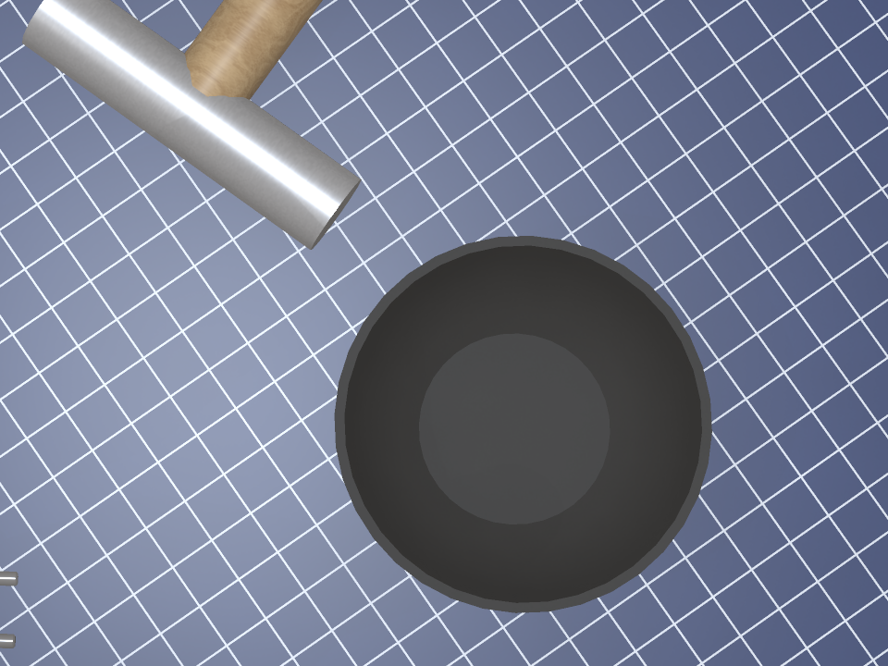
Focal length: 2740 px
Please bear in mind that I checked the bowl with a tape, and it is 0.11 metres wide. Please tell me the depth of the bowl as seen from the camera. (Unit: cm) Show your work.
Real size = 11.0 cm (given)
Edges: (354, 339), (691, 508)
Size in pixels = √((691 − 354)² + (508 − 339)²) = 377 px
Depth = focal length × real size / size in pixels = 2740 × 11.0 / 377 = 79.9 cm
